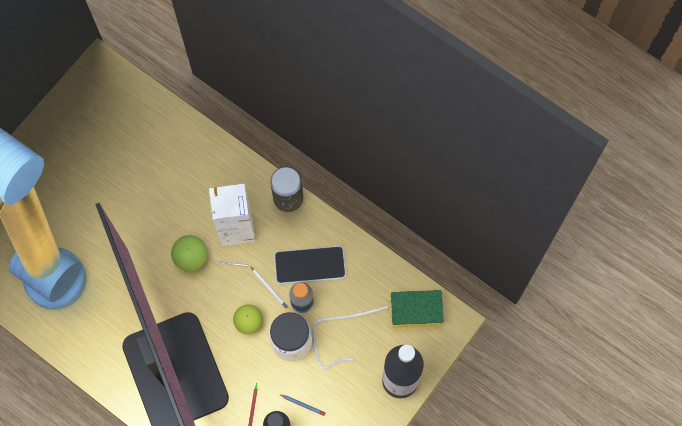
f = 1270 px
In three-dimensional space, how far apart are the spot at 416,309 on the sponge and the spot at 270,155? Approx. 1 meter.
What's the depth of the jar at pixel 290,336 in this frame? Approx. 2.57 meters.
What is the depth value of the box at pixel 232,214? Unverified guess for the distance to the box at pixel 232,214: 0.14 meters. Approx. 2.55 meters.
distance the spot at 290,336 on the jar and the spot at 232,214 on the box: Approx. 0.27 meters.
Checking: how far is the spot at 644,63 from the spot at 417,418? Approx. 1.2 meters.
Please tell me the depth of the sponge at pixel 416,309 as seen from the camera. Approx. 2.66 meters.
